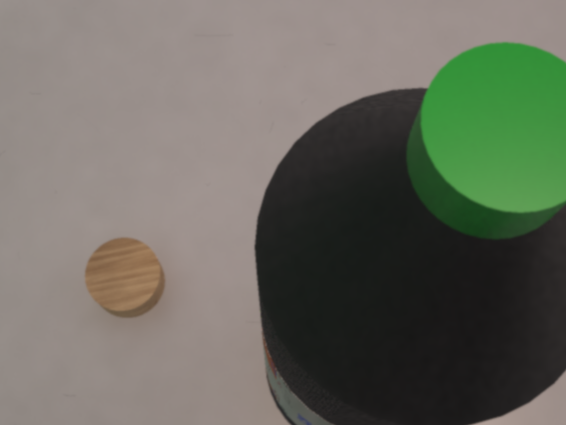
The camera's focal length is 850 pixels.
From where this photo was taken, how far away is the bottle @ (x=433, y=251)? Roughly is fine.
Approximately 16 centimeters.
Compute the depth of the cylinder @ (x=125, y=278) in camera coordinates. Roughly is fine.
Approximately 43 centimeters.
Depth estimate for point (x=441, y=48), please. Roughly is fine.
Approximately 49 centimeters.
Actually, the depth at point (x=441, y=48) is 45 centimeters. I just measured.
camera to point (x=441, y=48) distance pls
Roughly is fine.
45 centimeters.
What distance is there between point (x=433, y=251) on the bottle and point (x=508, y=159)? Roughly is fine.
Approximately 3 centimeters.
